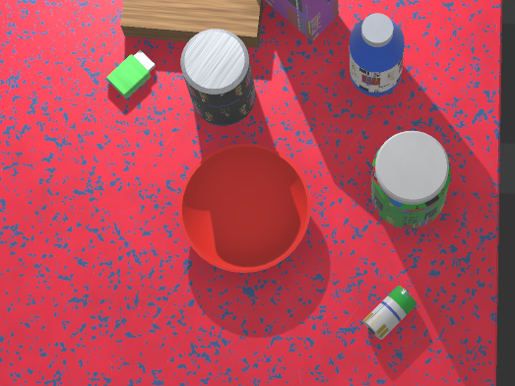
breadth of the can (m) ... 0.06
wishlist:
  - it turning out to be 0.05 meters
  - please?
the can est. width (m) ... 0.06
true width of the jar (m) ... 0.07
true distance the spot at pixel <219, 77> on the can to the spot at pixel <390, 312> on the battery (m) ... 0.28
